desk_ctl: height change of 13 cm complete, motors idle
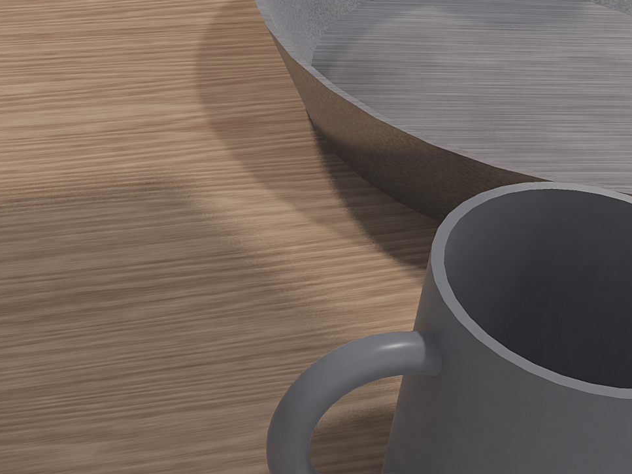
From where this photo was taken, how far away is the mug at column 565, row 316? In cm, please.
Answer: Close to 35 cm.
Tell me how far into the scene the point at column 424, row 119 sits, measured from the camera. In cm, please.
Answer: Approximately 50 cm.
